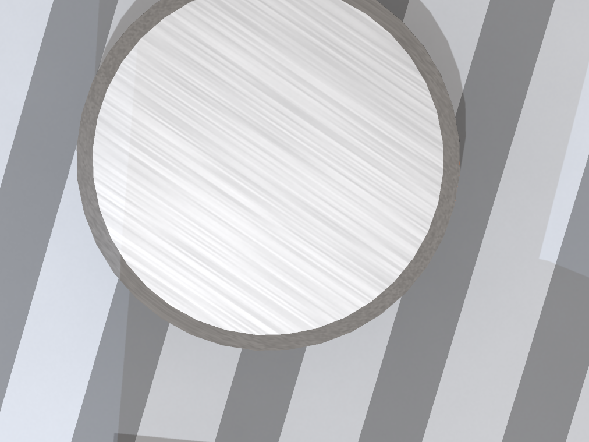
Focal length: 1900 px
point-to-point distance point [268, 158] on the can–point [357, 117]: 2.1 cm
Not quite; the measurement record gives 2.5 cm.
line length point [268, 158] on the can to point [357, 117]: 2.5 cm
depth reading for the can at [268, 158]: 48.4 cm
